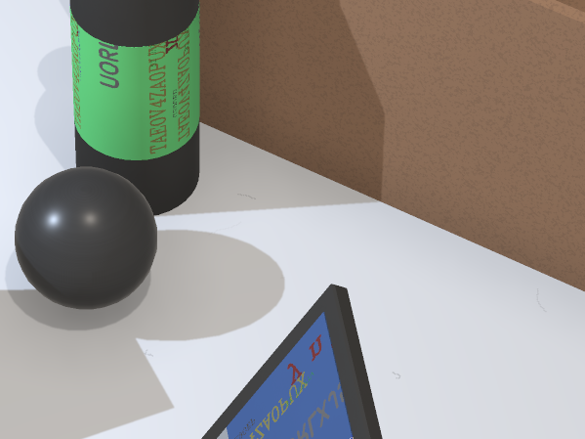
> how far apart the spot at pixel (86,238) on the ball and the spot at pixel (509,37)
0.7 feet.
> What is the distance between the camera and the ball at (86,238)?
5.5 feet.
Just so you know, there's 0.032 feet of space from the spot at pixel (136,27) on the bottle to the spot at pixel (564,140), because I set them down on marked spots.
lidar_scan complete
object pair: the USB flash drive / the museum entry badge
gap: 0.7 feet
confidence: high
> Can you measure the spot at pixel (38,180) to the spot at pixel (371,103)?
0.6 feet.
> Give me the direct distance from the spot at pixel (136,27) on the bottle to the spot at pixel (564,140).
I think there's been a mix-up: it looks like 0.7 feet, not 0.032 feet.
